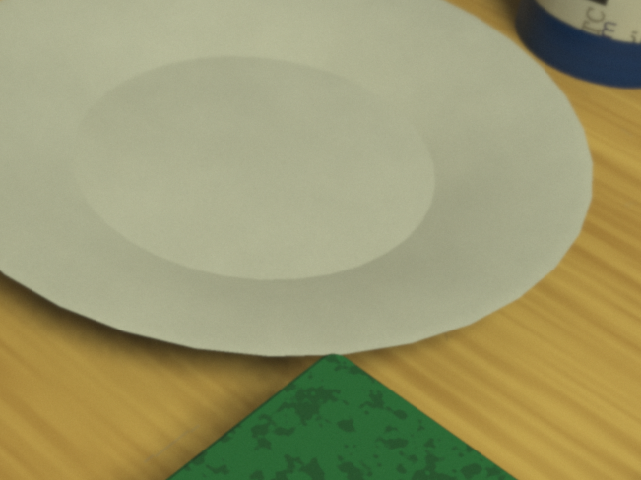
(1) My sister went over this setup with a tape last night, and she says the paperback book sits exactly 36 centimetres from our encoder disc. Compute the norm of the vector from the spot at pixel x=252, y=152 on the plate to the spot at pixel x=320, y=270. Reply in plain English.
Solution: In the real scene, the spot at pixel x=252, y=152 on the plate and the spot at pixel x=320, y=270 are separated by 4.2 centimetres, point to point.
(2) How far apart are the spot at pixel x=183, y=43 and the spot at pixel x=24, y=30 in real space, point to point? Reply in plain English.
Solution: As the crow flies, the spot at pixel x=183, y=43 to the spot at pixel x=24, y=30 is 4.2 centimetres.
